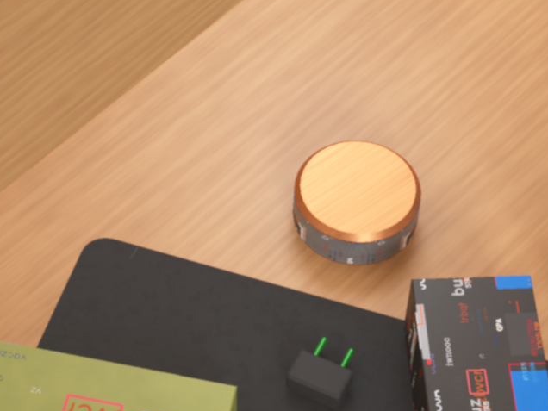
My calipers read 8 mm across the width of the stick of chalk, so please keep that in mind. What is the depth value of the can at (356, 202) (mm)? 1150 mm
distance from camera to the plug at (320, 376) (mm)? 1090 mm
